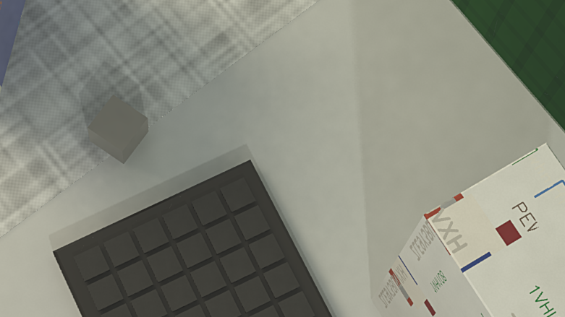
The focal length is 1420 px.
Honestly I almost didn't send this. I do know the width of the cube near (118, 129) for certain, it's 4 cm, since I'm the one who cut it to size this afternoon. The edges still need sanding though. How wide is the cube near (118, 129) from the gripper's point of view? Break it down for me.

True size = 4.0 cm (from the question)
No estimate is needed, so the answer is 4.0 cm.
